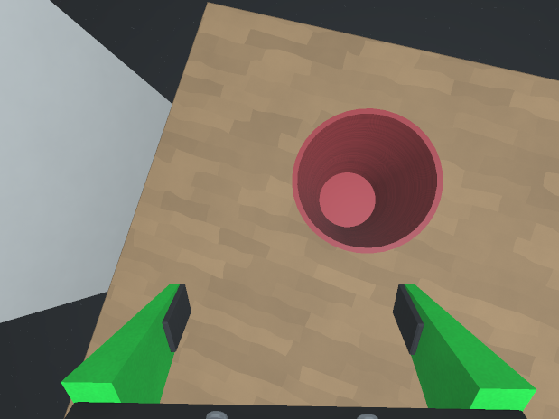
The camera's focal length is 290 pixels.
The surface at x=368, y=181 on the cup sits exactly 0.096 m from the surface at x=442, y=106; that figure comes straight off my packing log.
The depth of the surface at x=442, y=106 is 0.265 m.
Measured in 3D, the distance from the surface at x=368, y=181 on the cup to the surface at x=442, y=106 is 0.096 m.
